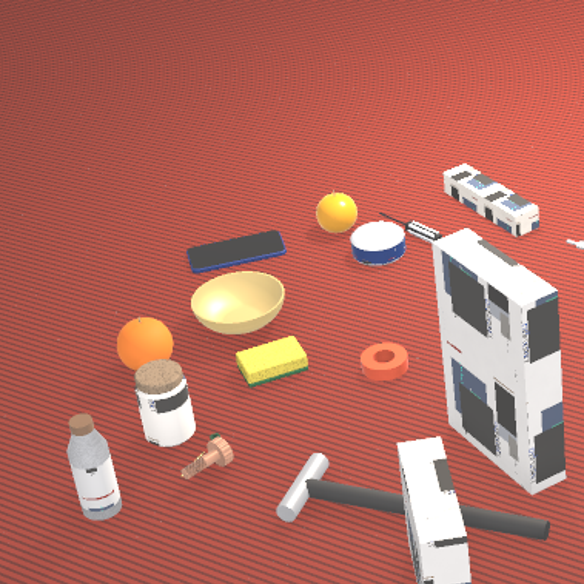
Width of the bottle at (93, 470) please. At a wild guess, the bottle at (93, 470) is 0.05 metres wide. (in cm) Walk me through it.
Distance from the camera ≈ 209.0 cm
Edges: (73, 471), (111, 462)
Size in the image = √((111 − 73)² + (471 − 462)²) = 39 px
Focal length ≈ 1640 px
True size = distance from the camera × size in the image / focal length = 209.0 × 39 / 1640 = 5.0 cm
